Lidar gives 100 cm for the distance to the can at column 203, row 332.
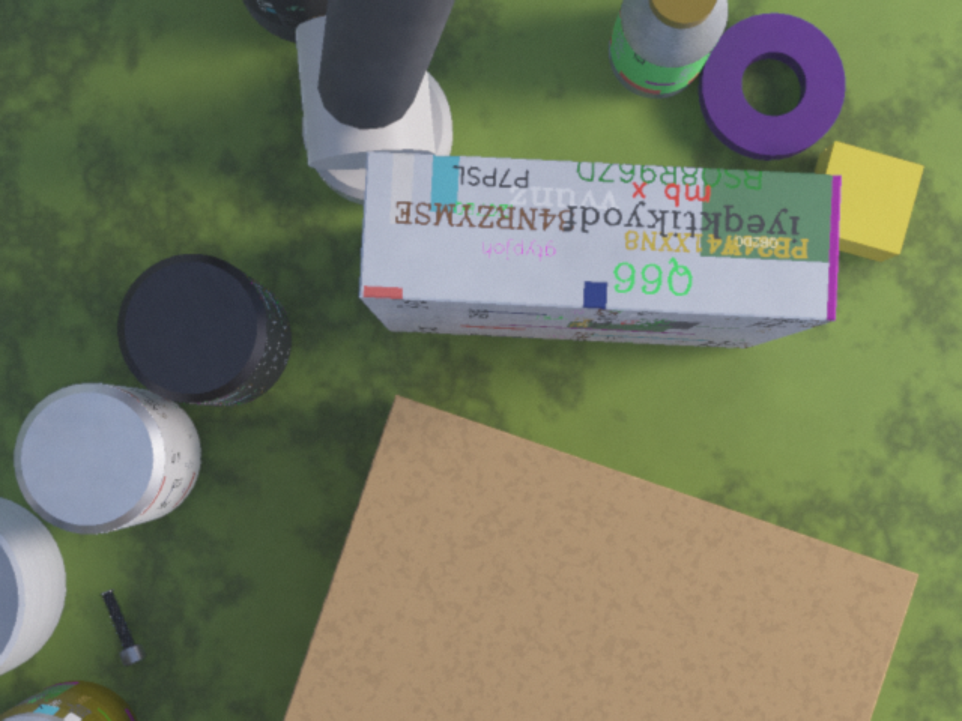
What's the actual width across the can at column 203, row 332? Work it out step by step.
Distance from the camera ~ 100.0 cm, as given
Opposite edges: (197, 402), (211, 256)
Size in pixels = sqrt((211 - 197)**2 + (402 - 256)**2) = 147 px
Focal length ~ 2000 px
Real size = distance from the camera * size in pixels / focal length = 100.0 * 147 / 2000 = 7.3 cm
